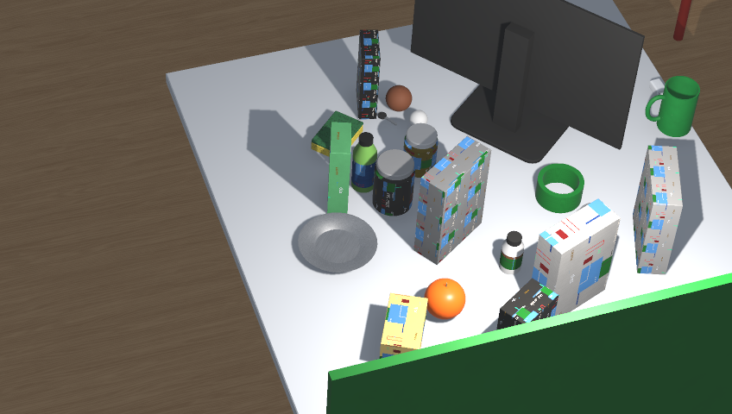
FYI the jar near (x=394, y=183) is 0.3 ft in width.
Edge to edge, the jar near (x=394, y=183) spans 0.3 ft.
